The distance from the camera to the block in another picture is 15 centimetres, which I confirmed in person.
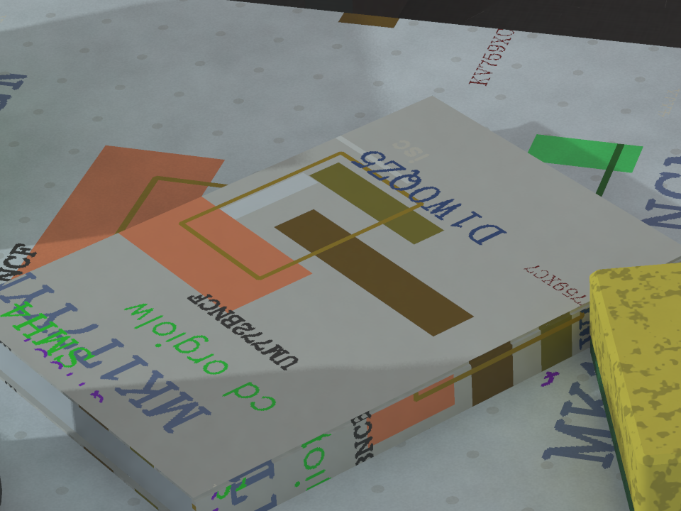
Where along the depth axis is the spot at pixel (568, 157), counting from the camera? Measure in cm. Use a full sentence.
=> The spot at pixel (568, 157) is at a depth of 102.4 cm.
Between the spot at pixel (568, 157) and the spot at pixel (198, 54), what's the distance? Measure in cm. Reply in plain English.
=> Straight-line distance, the spot at pixel (568, 157) to the spot at pixel (198, 54): 15.4 cm.
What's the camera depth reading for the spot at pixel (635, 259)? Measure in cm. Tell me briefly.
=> The spot at pixel (635, 259) sits 94 cm from the camera.
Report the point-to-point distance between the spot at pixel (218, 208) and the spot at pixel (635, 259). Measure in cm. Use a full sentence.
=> A string stretched from the spot at pixel (218, 208) to the spot at pixel (635, 259) would measure 13.8 cm.
